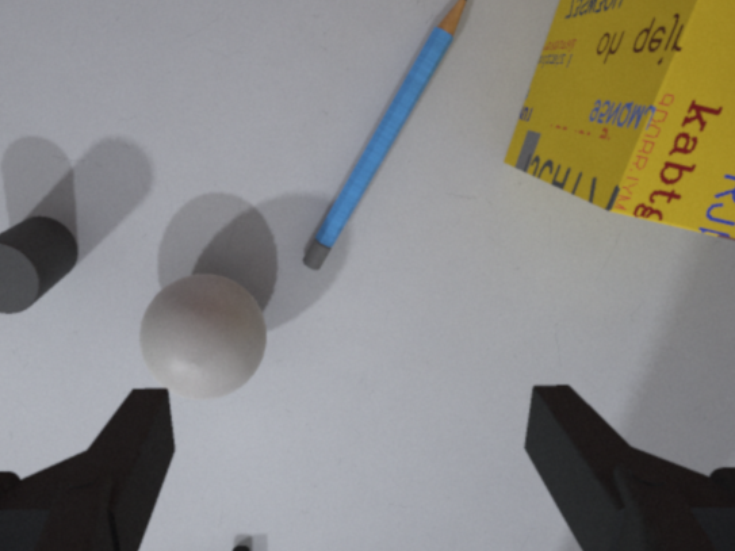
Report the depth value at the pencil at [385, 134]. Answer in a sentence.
That's 10 inches.
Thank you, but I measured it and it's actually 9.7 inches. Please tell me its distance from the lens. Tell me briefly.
9.7 inches, as you mentioned.
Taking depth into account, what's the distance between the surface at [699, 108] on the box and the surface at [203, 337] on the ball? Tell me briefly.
Straight line: 6.9 inches.
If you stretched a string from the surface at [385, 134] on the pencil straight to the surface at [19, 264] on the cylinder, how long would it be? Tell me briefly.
Straight line: 6.2 inches.
